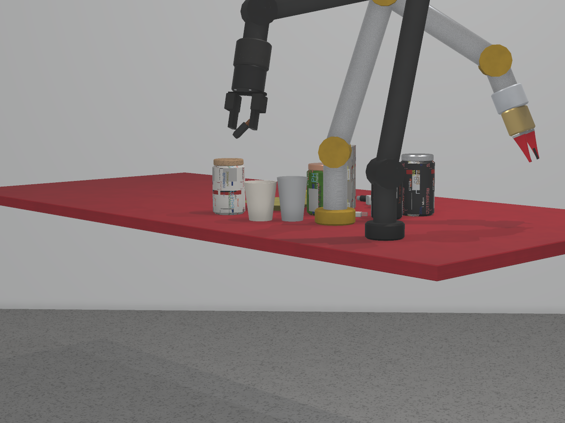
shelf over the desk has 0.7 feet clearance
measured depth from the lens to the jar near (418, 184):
8.3 feet.
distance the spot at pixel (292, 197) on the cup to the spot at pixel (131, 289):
9.4 feet.
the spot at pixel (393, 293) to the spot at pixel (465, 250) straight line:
10.2 feet.
